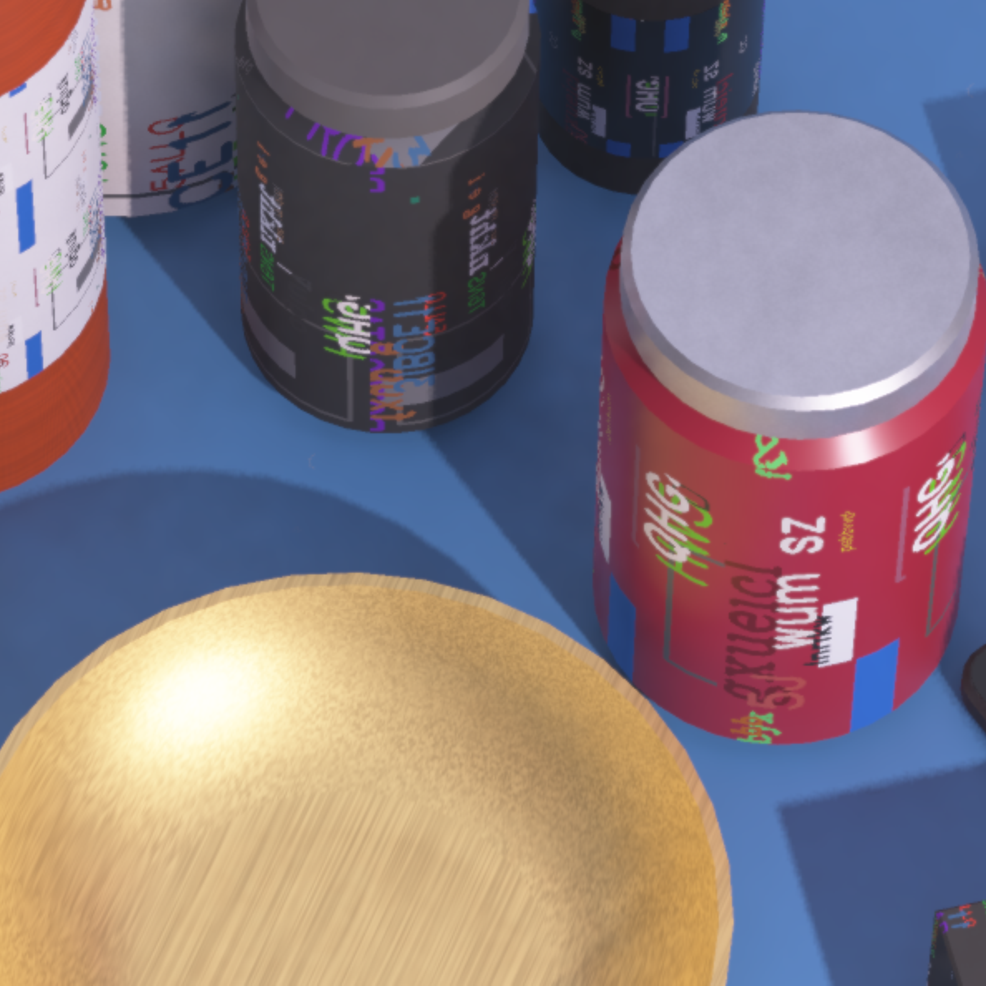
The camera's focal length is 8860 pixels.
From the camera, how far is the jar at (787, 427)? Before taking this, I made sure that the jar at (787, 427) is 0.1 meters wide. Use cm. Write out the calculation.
Physical size: about 10.0 cm (as stated)
Edges: (600, 410), (975, 444)
Size in the image = sqrt((975 - 600)^2 + (444 - 410)^2) = 377 px
Depth = focal length * physical size / size in the image = 8860 * 10.0 / 377 = 235.0 cm
